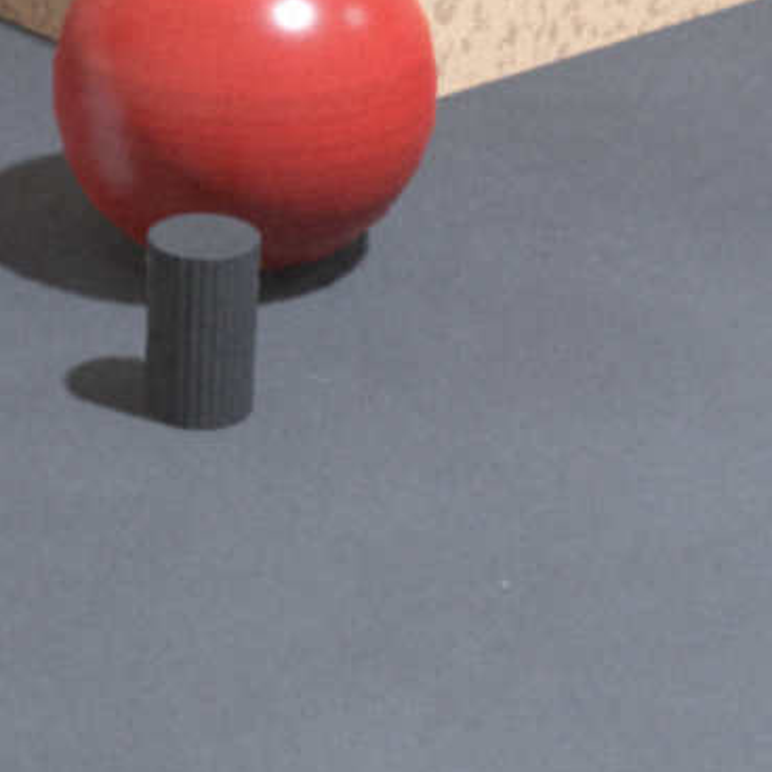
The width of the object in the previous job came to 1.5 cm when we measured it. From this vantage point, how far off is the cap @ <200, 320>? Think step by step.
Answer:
Physical size ≈ 1.7 cm
Edge pixels: (146, 320), (255, 323)
Apparent size = sqrt((255 - 146)^2 + (323 - 320)^2) = 109 px
Focal length ≈ 2220 px
Distance = focal length * physical size / apparent size = 2220 * 1.7 / 109 = 34.6 cm
